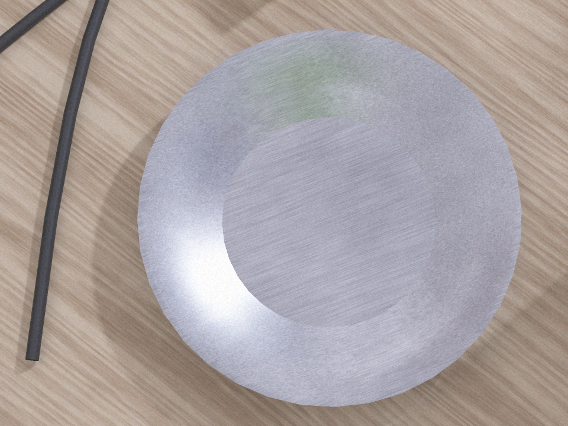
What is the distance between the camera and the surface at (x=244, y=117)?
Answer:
832 millimetres.
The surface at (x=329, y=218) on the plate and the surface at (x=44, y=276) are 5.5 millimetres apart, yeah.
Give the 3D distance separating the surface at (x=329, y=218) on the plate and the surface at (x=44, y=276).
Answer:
I think there's been a mix-up: it looks like 143 millimetres, not 5.5 millimetres.
